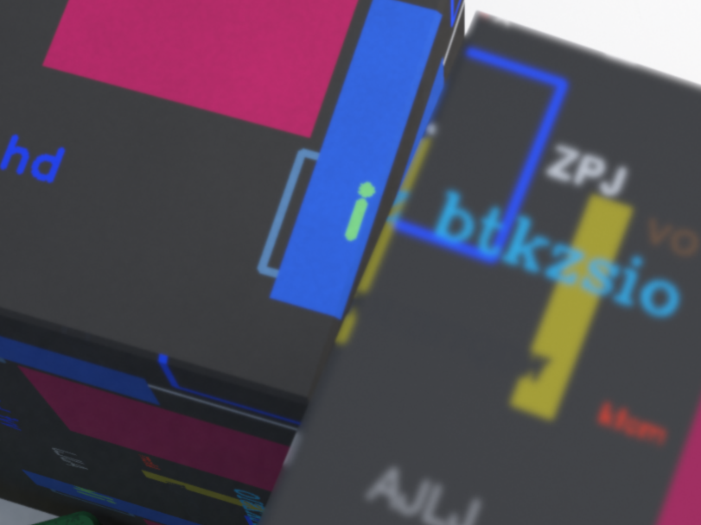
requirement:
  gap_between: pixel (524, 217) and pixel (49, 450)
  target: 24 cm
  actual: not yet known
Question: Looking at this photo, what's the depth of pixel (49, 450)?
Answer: 31.7 cm

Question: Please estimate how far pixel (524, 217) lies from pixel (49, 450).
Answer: 18.9 cm

